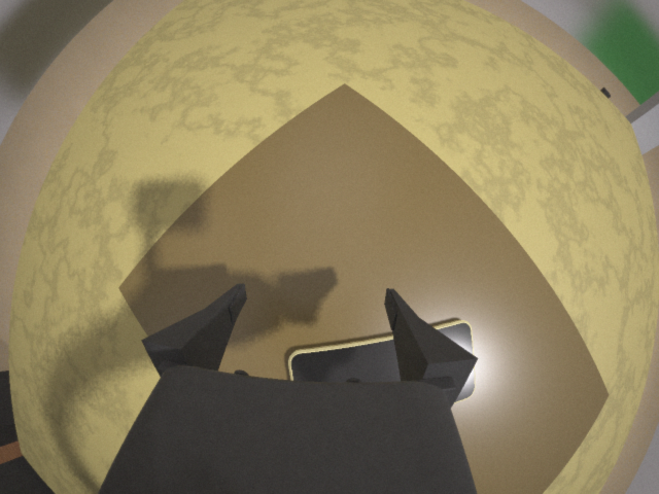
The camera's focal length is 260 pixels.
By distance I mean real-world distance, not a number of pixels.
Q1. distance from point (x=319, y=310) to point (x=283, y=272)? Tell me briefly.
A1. That's roughly 0.039 meters.

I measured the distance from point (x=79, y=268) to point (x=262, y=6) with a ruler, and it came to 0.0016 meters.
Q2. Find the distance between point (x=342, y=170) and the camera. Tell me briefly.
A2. Close to 0.208 meters.

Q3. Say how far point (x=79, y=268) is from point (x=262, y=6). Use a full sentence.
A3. About 0.427 meters, going by the photo. Is 0.0016 meters a typo?

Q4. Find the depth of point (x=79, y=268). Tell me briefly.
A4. The depth is 0.185 meters.

